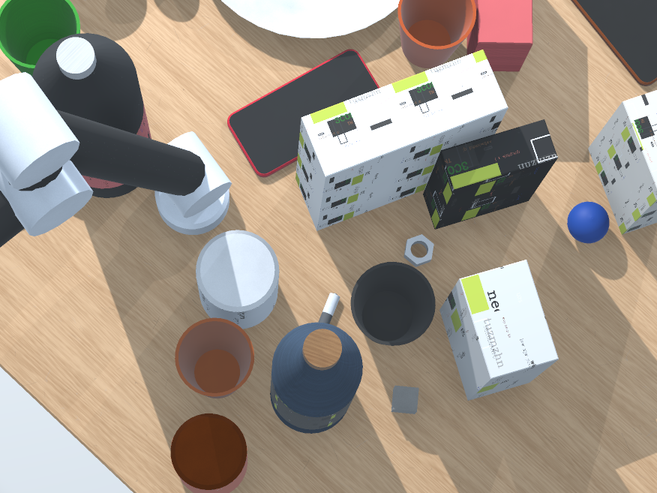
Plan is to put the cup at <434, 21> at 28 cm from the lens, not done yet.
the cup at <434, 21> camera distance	173 cm
